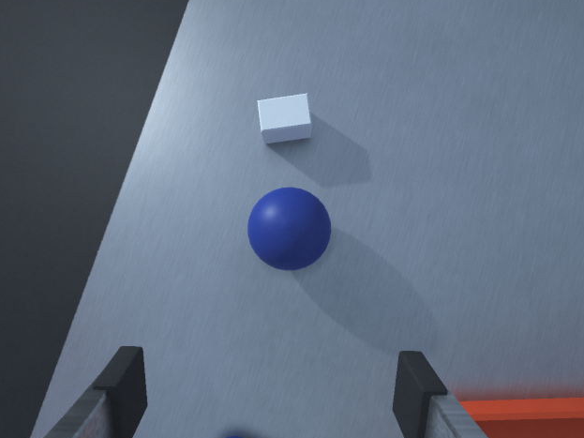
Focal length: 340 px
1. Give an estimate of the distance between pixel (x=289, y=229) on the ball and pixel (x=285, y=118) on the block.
approximately 10.1 centimetres
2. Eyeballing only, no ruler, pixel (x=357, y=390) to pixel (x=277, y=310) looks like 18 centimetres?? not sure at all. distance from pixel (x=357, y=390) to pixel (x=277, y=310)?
approximately 9.4 centimetres
